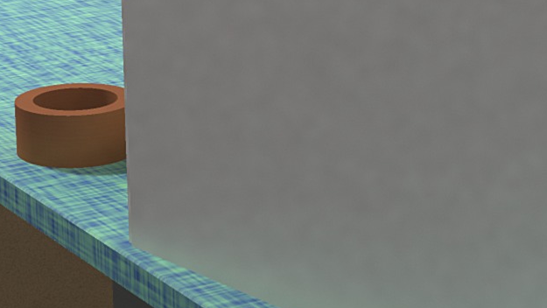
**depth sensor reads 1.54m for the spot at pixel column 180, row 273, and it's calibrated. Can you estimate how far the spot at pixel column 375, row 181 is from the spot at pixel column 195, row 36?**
Measured point to point, the spot at pixel column 195, row 36 and the spot at pixel column 375, row 181 are 0.2m apart.

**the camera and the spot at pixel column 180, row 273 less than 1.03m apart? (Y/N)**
N

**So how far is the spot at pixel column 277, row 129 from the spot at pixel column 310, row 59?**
Going straight from the spot at pixel column 277, row 129 to the spot at pixel column 310, row 59 covers 0.07m.

